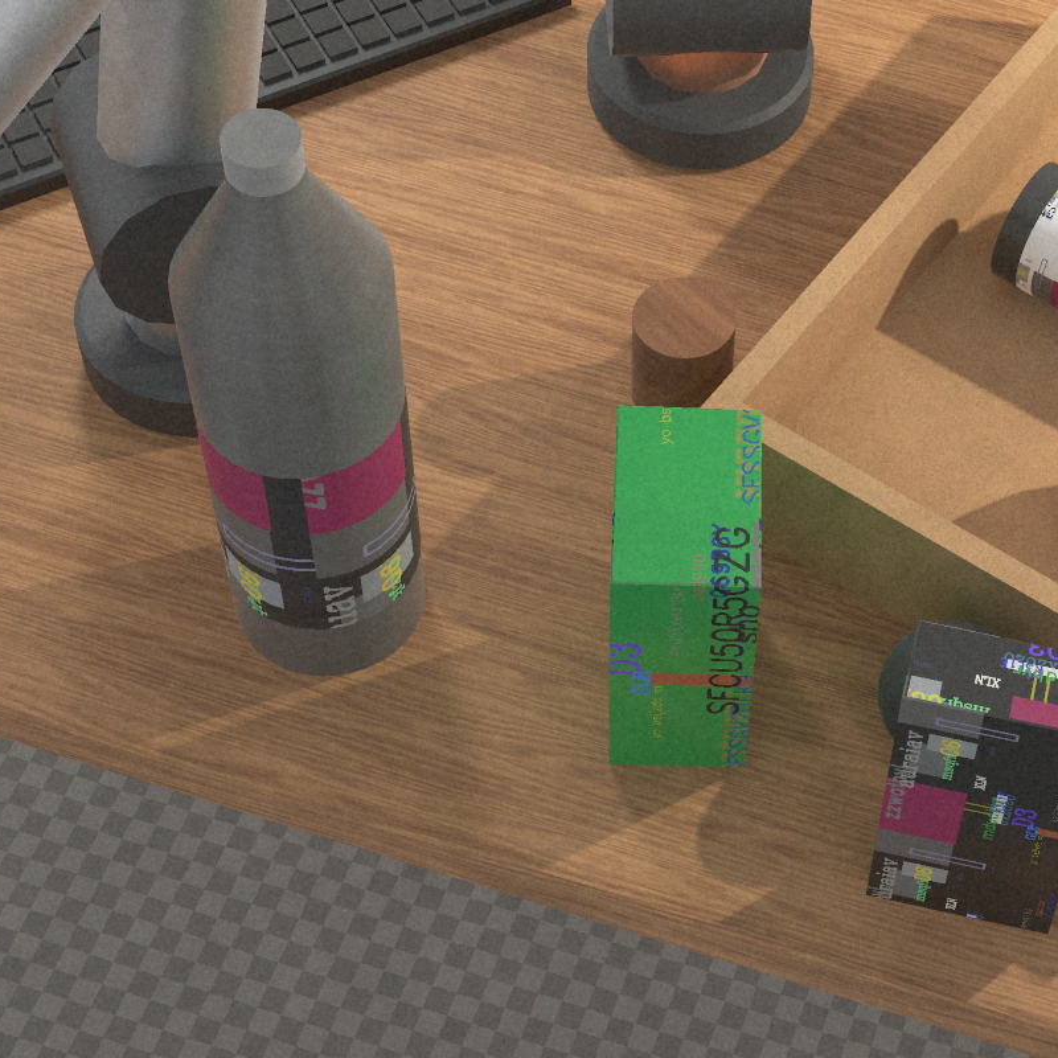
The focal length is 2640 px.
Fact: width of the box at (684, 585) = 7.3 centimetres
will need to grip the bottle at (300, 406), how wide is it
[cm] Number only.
10.2
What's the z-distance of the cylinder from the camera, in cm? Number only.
151.6
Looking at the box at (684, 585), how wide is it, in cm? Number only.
7.3
